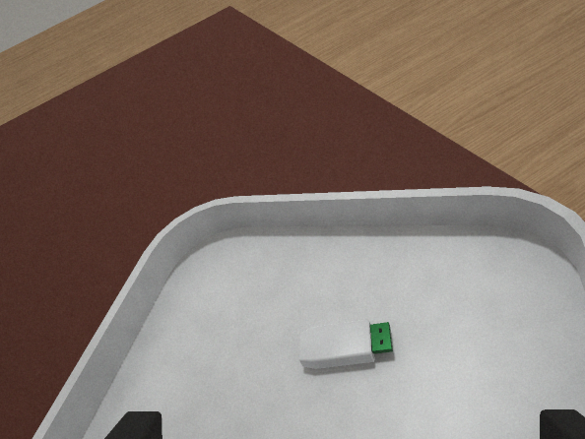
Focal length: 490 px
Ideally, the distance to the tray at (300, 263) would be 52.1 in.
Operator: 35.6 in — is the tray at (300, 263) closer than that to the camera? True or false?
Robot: true
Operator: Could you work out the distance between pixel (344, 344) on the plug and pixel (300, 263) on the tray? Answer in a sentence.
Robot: That's roughly 2.6 in.
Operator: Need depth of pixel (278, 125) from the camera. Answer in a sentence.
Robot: Its depth is about 15.6 in.
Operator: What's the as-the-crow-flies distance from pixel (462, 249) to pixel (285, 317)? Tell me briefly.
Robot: approx 3.9 in
